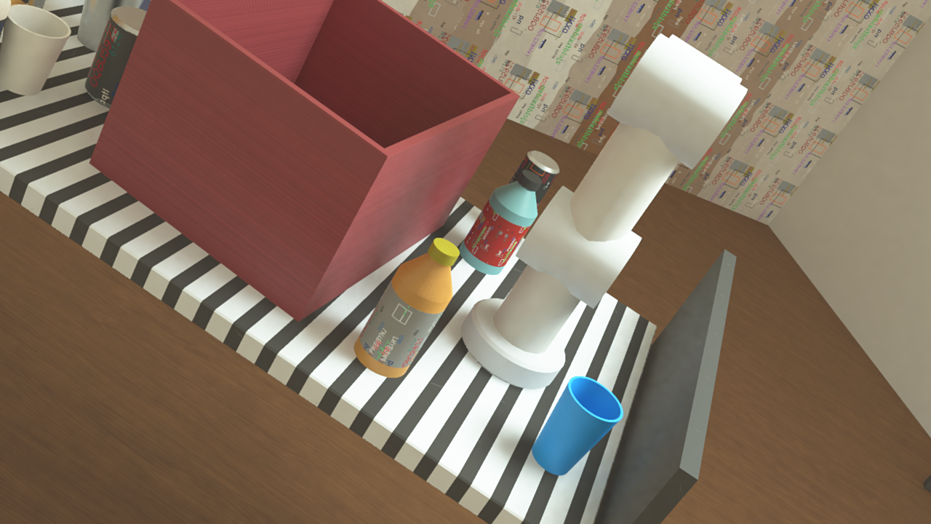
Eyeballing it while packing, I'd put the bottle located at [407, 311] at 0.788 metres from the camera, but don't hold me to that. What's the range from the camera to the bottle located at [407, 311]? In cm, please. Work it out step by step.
True size ≈ 16.3 cm
Endpoints: (372, 370), (449, 242)
Size in the image = √((449 - 372)² + (370 - 242)²) = 149 px
Focal length ≈ 1020 px
Distance from the camera = focal length · true size / size in the image = 1020 · 16.3 / 149 = 111.6 cm
